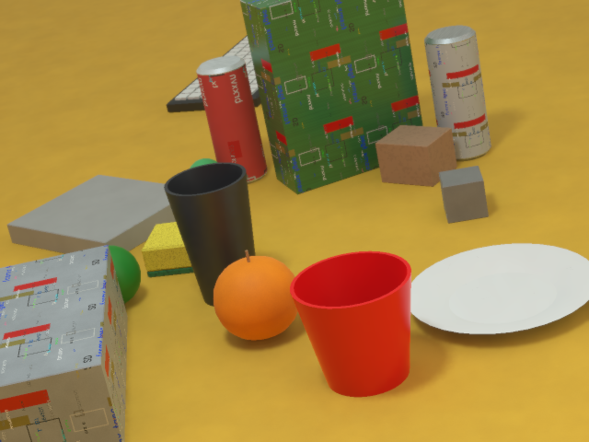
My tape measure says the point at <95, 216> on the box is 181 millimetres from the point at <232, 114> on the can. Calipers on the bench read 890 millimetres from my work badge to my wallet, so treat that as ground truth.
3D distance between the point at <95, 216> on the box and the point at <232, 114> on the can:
181 millimetres
